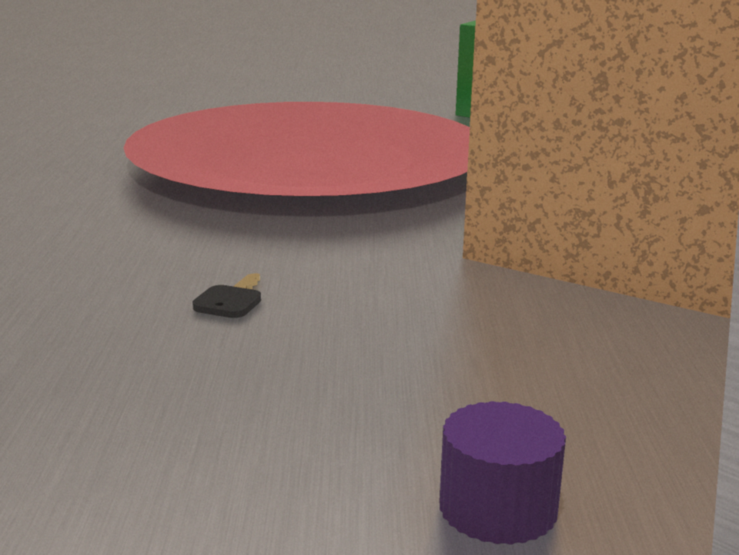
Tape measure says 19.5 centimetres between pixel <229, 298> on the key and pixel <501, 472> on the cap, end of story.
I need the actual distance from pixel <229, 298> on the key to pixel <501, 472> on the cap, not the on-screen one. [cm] Straight line: 19.5 centimetres.
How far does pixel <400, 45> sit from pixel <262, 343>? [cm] I get 75.3 centimetres.
